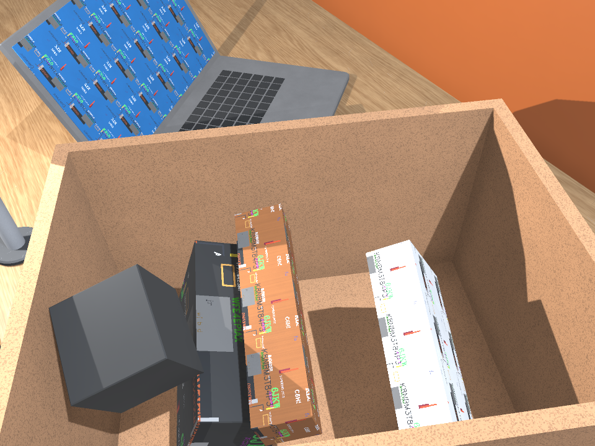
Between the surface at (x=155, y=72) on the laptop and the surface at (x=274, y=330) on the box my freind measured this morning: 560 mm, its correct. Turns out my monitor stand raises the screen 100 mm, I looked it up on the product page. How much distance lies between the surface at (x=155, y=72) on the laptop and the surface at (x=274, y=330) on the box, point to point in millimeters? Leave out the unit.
560

